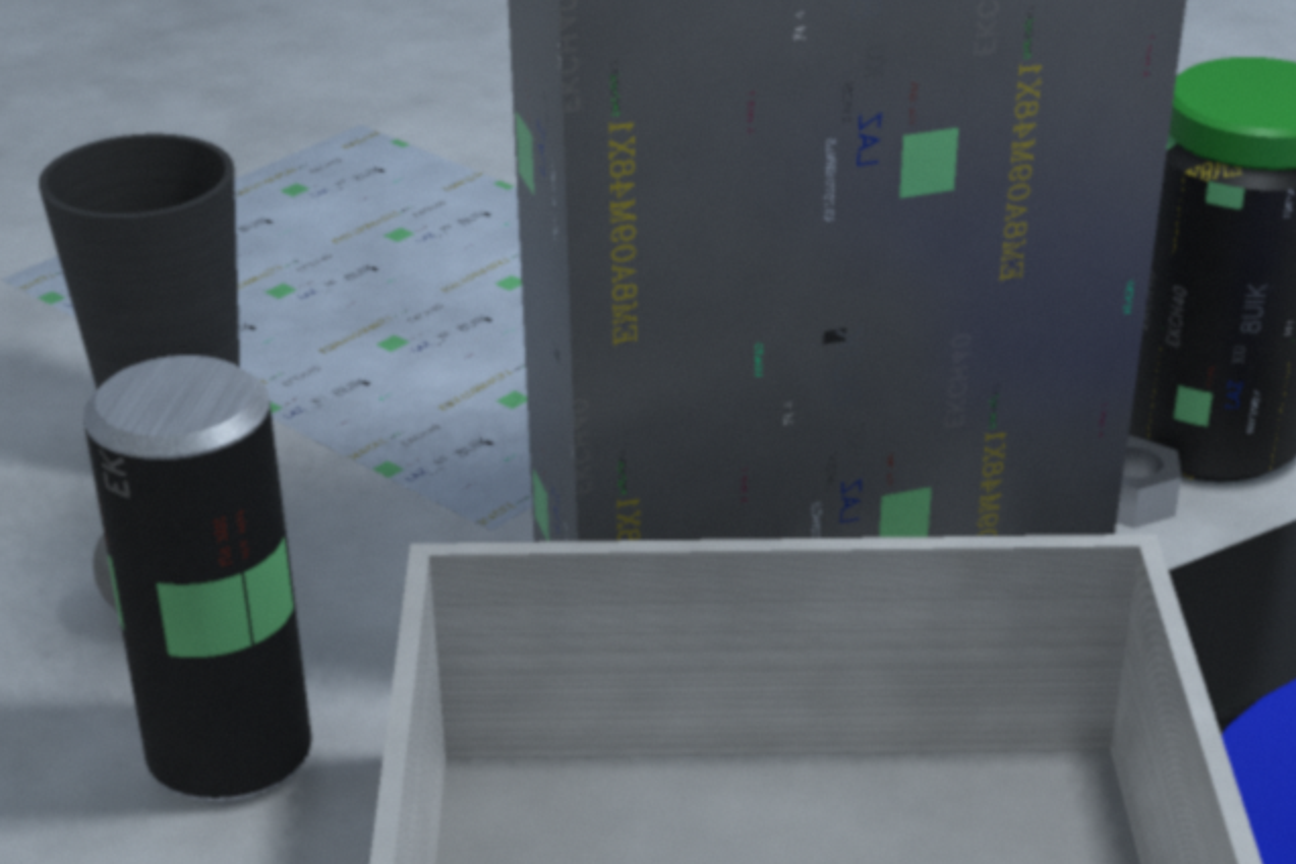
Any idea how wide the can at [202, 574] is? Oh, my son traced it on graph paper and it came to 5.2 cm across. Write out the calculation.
Physical size = 5.2 cm (your figure)
So the width is 5.2 cm.
